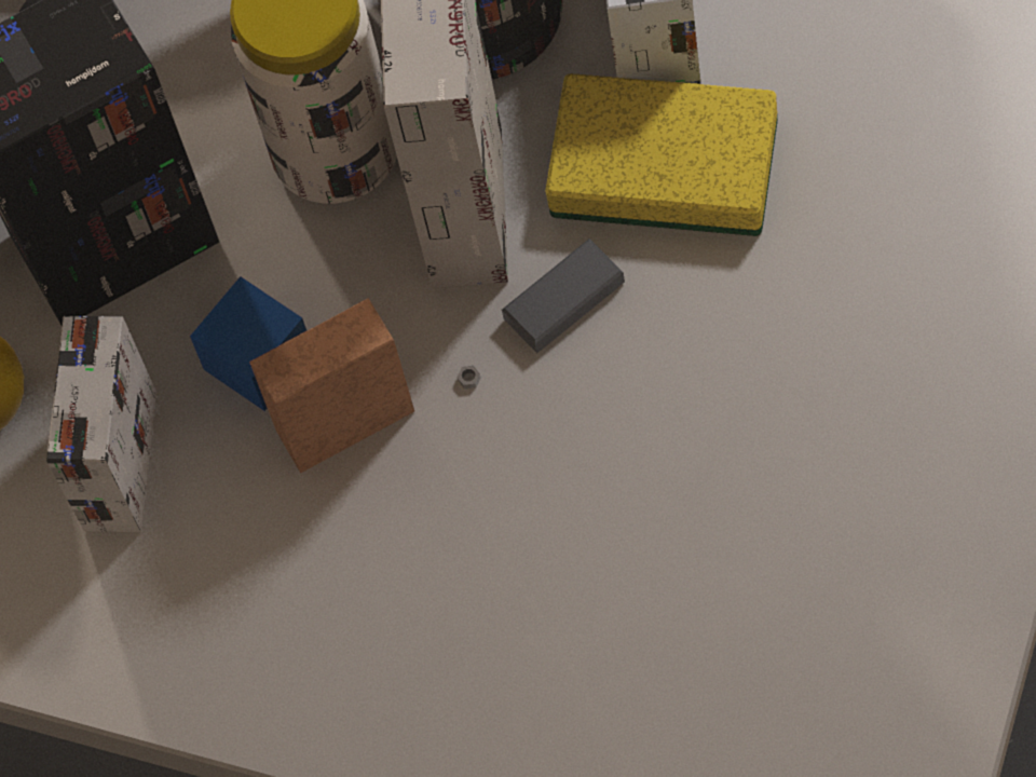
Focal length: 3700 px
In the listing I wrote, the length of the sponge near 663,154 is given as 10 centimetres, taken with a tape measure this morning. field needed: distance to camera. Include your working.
Actual span = 10.0 cm (as stated)
Endpoints: (553, 144), (770, 163)
Span in the image = sqrt((770 - 553)^2 + (163 - 144)^2) = 218 px
Depth = focal length * actual span / span in the image = 3700 * 10.0 / 218 = 169.7 cm
